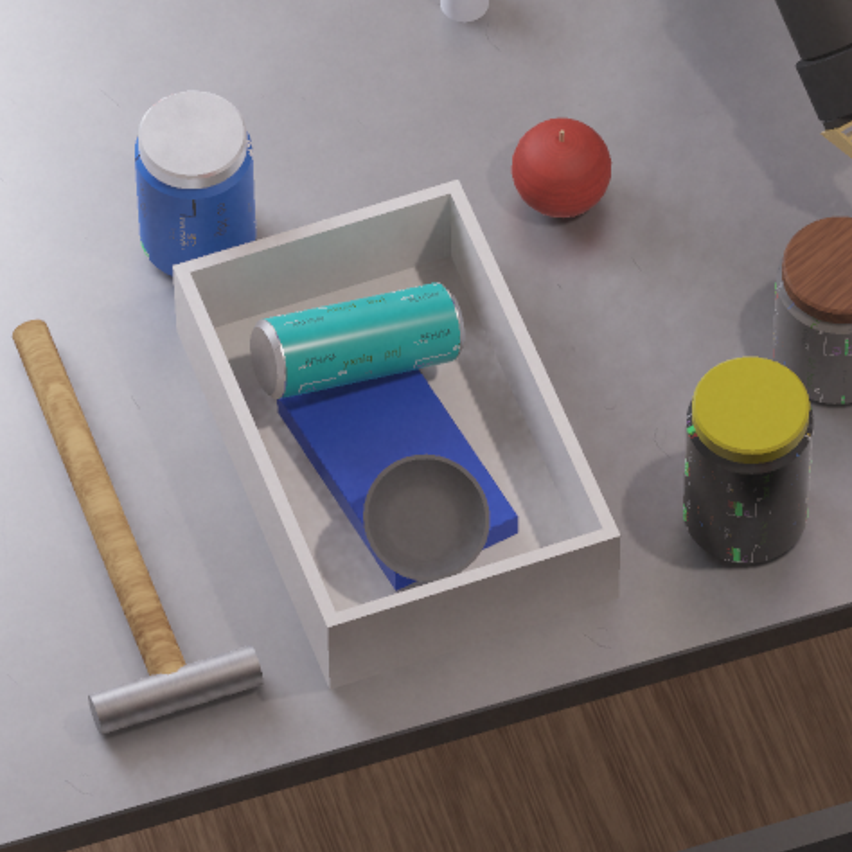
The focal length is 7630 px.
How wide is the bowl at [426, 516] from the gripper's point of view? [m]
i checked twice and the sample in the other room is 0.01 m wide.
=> Around 0.08 m, I'd say.
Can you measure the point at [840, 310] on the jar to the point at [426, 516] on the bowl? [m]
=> ~0.3 m
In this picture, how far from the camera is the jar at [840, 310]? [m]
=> Depth: 4.96 m.
